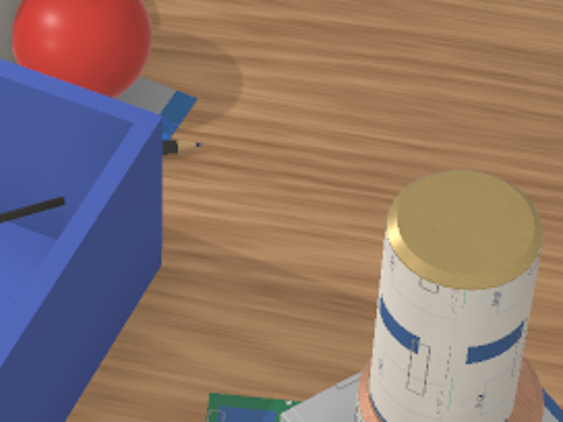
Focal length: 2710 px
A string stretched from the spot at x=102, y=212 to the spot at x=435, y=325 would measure 263 mm.
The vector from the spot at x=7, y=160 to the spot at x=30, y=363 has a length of 169 mm.
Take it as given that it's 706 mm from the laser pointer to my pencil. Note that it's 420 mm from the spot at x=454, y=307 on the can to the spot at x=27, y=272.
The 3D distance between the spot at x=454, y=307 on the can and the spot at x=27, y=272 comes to 420 mm.
